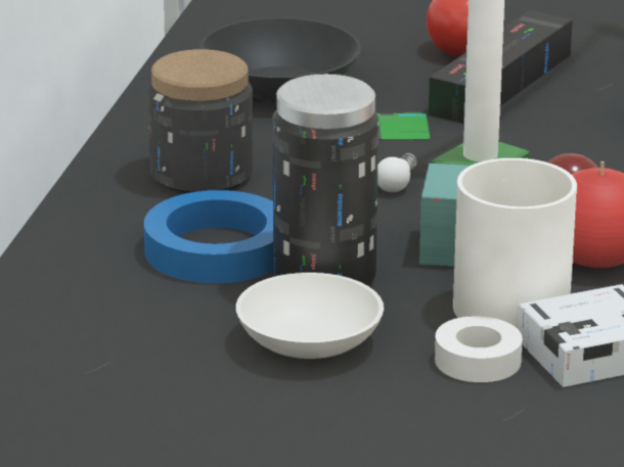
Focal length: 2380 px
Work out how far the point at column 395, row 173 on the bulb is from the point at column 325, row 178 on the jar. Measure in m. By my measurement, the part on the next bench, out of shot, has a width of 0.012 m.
0.2

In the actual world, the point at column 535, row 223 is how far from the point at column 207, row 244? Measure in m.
0.26

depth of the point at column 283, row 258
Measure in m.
1.73

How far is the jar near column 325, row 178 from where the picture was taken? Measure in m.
1.68

